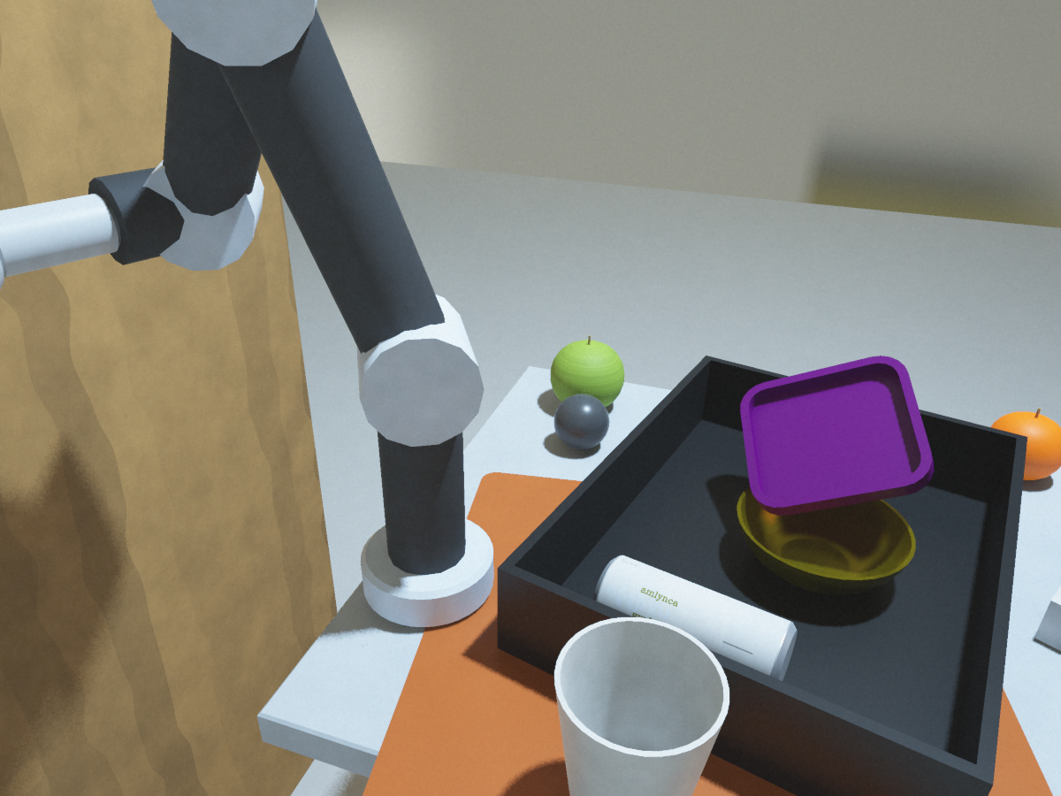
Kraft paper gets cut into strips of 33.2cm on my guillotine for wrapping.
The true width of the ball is 5.4cm.
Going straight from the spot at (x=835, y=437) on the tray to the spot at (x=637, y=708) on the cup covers 30.8cm.
